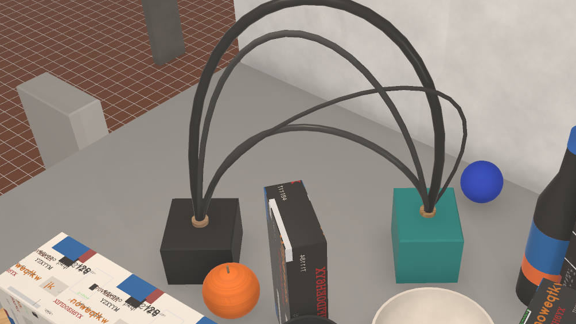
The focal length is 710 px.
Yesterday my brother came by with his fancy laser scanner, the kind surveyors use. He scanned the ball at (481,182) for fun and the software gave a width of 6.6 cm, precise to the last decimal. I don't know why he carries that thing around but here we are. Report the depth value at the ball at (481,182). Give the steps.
Actual size = 6.6 cm (your figure)
Opposite edges: (460, 181), (502, 181)
Size in the image = 502 − 460 = 42 px
Depth = focal length × actual size ÷ size in the image = 710 × 6.6 ÷ 42 = 111.6 cm
